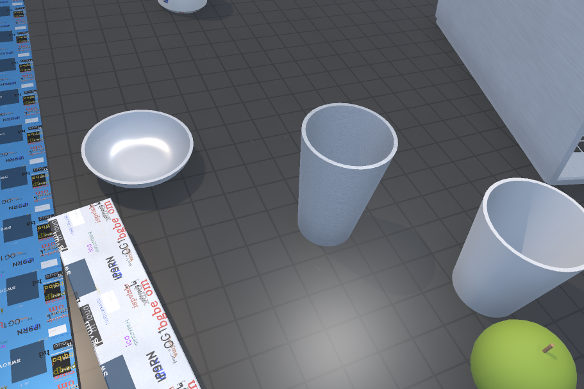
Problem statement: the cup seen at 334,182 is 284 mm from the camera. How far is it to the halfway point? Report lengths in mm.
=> 142 mm
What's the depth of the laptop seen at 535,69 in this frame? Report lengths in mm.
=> 404 mm
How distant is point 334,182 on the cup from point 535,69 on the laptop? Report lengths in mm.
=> 243 mm
